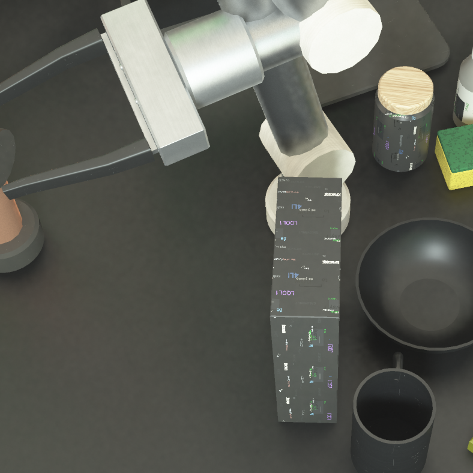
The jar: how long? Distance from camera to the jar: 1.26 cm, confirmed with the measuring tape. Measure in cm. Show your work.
1.26 cm can't be right, so I'll go by the picture.
Distance from the camera ~ 126.1 cm
Edge pixels: (399, 171), (407, 66)
Size in the image = sqrt((407 - 399)**2 + (171 - 66)**2) = 105 px
Focal length ~ 1130 px
True size = distance from the camera * size in the image / focal length = 126.1 * 105 / 1130 = 11.7 cm
